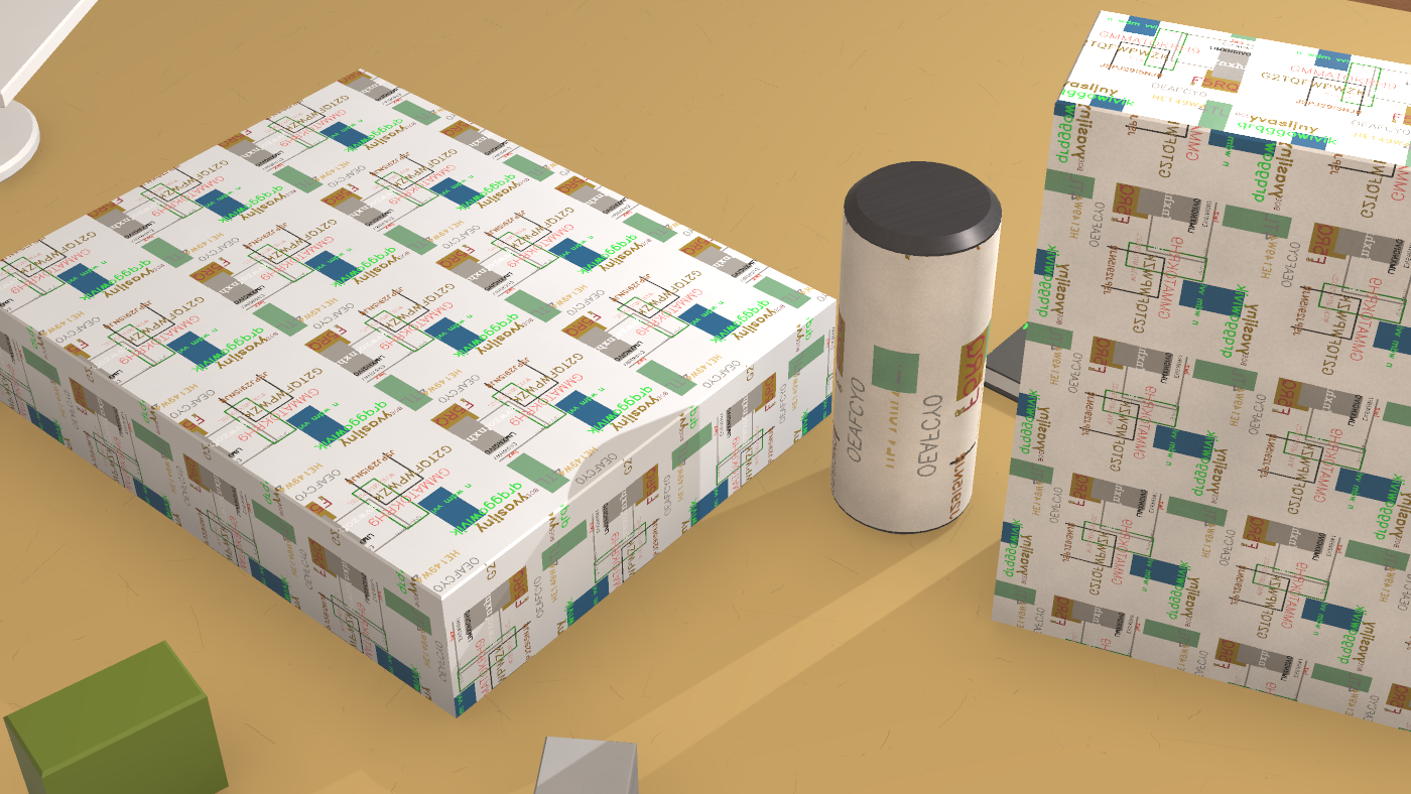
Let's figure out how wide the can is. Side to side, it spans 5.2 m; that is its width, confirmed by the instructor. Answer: 5.2 m can't be right. It looks like about 5.2 cm.
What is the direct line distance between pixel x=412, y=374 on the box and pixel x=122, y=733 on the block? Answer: around 17.3 cm
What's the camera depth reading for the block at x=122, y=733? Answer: around 61.5 cm
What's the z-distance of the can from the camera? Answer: around 68.3 cm
